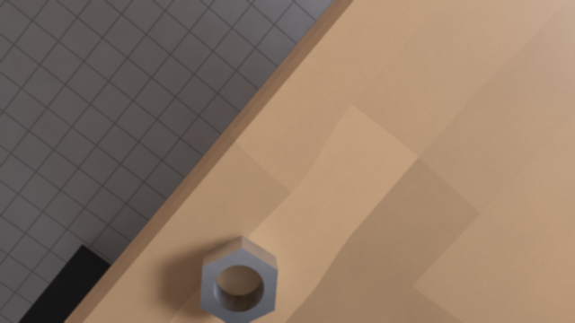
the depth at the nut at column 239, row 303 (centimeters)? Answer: About 14.8 centimetres.
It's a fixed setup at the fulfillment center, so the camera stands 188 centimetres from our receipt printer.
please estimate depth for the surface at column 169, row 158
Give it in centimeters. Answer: I'd estimate 87.3 centimetres.
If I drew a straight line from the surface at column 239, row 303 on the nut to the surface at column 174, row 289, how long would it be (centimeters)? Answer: The distance is about 1.8 centimetres.
